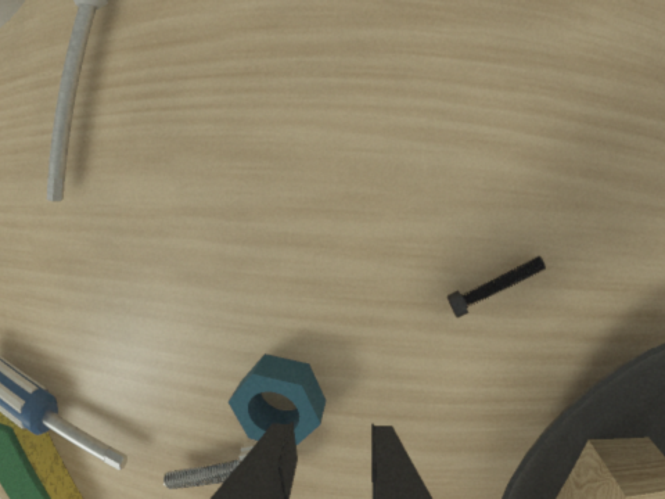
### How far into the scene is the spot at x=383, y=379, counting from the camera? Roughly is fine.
15cm

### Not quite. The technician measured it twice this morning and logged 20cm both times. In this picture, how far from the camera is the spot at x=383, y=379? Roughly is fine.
20cm

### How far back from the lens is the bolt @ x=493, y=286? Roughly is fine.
17cm

